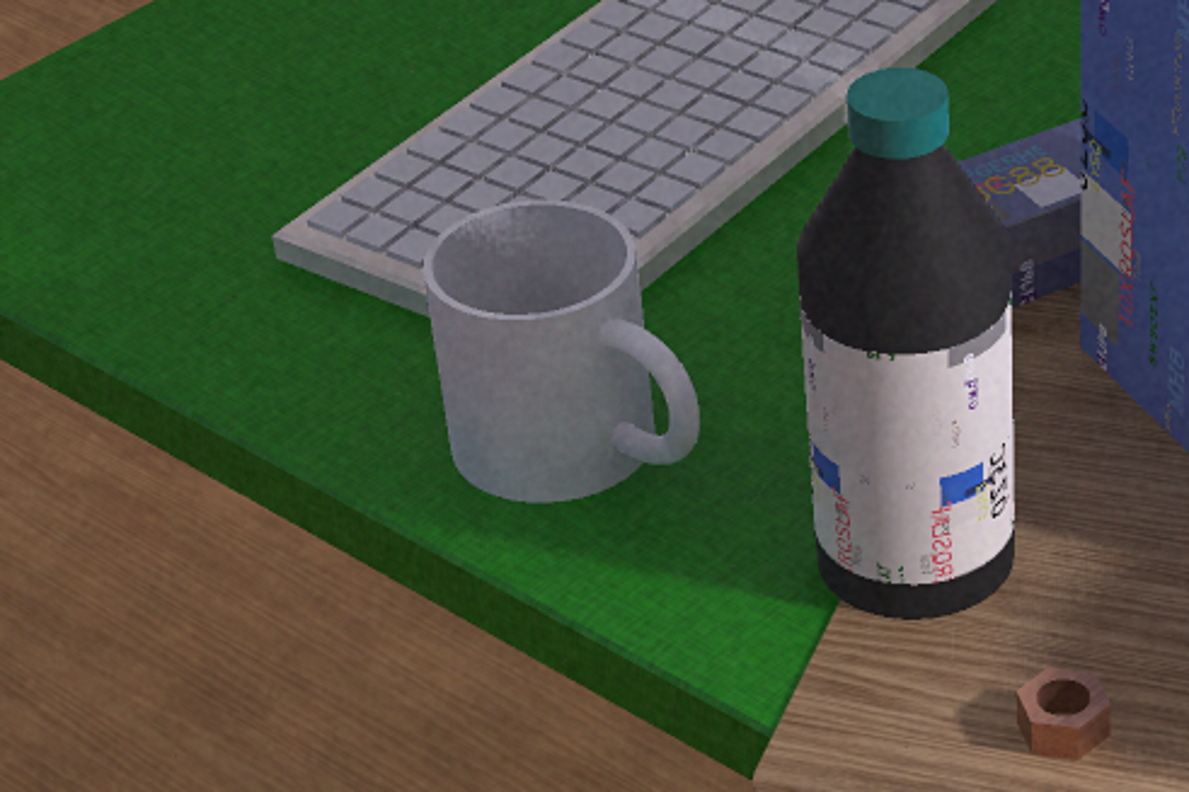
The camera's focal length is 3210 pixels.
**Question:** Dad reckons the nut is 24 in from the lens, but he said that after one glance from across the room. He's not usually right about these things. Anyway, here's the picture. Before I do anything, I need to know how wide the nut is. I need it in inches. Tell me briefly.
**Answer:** Approximately 1.1 in.

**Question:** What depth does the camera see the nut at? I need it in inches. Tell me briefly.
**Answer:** Its depth is about 39.4 in.

